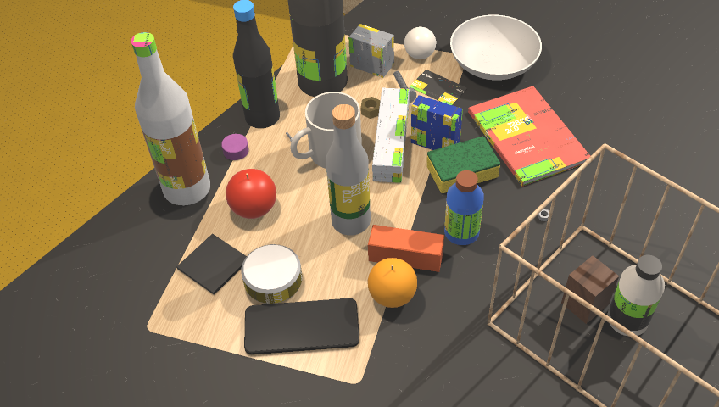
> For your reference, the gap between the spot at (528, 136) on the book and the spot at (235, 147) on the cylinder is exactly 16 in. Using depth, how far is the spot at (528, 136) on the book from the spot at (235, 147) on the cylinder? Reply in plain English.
Using the given value, 16 in.
